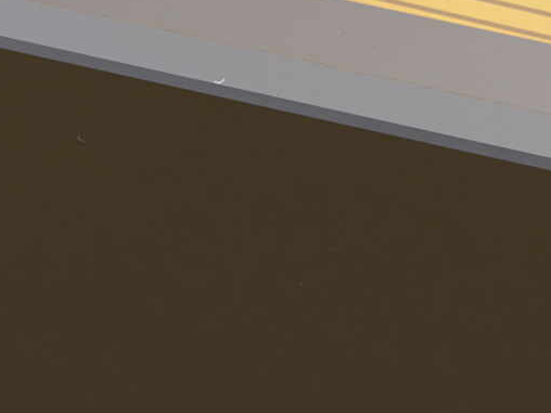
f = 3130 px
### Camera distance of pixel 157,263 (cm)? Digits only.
40

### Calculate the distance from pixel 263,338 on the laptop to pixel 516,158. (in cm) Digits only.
6

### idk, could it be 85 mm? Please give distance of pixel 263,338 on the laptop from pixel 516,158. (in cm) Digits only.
6

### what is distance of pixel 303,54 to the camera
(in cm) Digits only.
67.9

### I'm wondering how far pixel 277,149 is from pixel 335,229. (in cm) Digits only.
1.5

